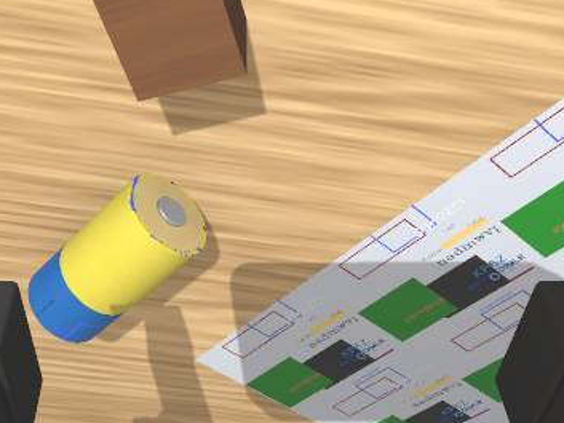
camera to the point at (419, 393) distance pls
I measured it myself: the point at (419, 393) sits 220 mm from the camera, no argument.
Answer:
220 mm
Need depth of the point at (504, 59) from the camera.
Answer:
145 mm
